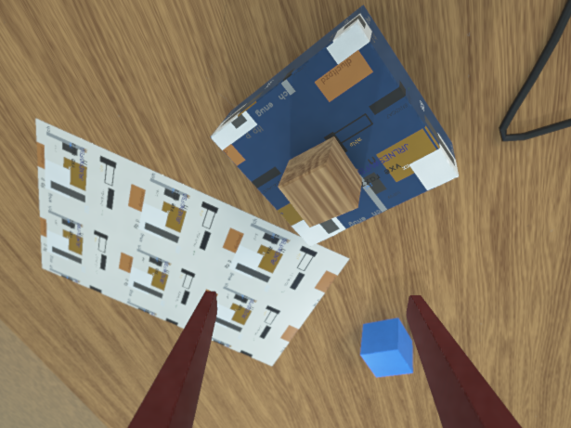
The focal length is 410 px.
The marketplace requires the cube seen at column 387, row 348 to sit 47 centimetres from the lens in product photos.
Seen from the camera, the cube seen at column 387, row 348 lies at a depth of 38 centimetres.
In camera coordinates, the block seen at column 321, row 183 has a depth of 23 centimetres.
